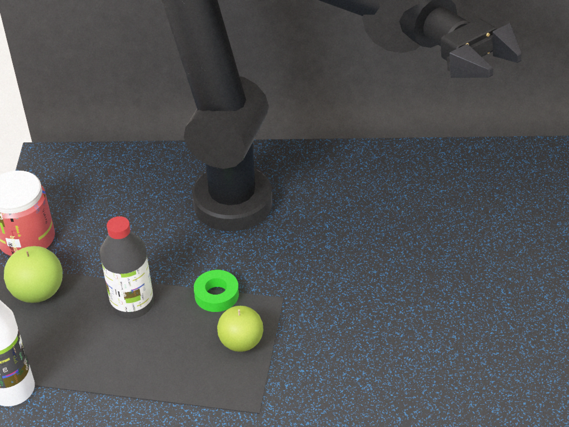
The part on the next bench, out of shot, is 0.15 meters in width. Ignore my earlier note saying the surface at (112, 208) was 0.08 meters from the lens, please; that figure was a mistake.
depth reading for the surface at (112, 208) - 1.64 meters
